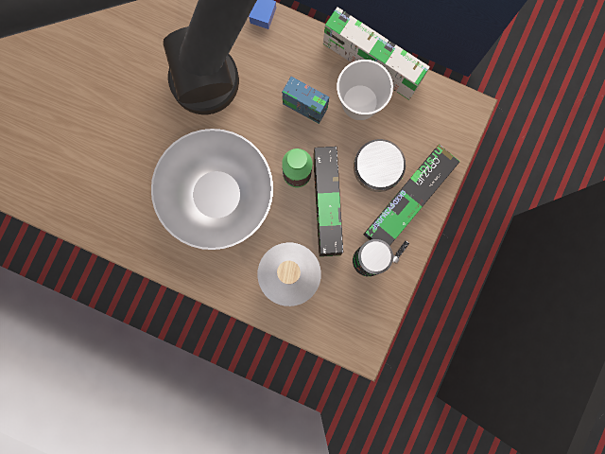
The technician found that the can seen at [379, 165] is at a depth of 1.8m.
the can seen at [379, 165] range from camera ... 1.8m
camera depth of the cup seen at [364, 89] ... 1.86m
